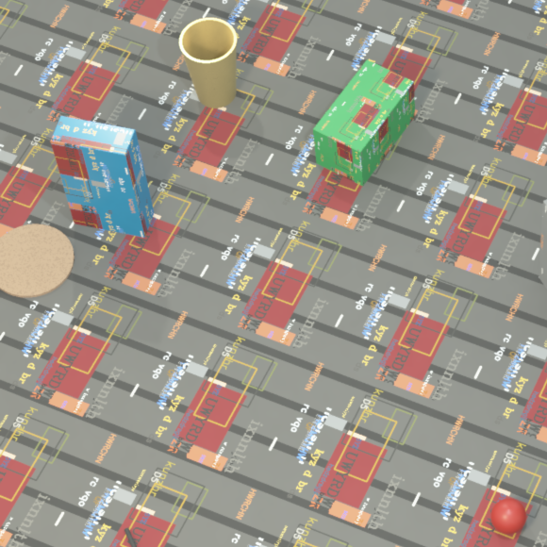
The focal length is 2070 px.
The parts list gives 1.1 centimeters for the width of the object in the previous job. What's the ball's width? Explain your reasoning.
Depth ≈ 227.1 cm
Opposite edges: (495, 503), (520, 528)
Apparent size = sqrt((520 - 495)^2 + (528 - 503)^2) = 35 px
Real size = depth * apparent size / focal length = 227.1 * 35 / 2070 = 3.8 cm
